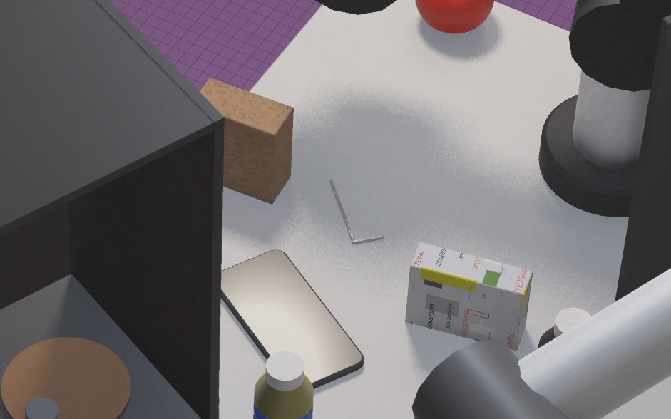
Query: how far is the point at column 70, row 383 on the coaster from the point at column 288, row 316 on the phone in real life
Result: 46 cm
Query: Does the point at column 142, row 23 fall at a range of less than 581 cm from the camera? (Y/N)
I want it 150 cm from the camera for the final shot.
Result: Y
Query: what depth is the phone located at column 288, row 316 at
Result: 247 cm
